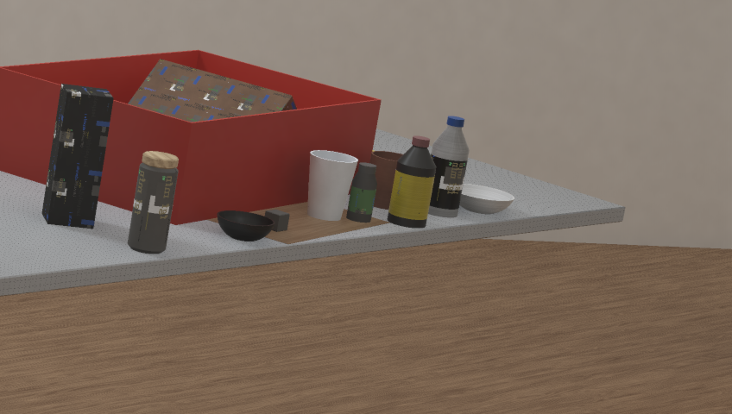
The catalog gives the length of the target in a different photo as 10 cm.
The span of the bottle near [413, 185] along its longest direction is 16 cm.
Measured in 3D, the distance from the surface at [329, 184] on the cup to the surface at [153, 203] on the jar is 52 cm.
